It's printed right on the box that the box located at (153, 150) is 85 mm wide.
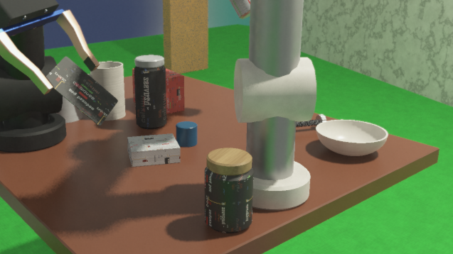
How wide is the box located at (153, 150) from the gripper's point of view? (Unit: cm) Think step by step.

Physical size ≈ 8.5 cm (your figure)
There's nothing to calculate: the width is 8.5 cm.
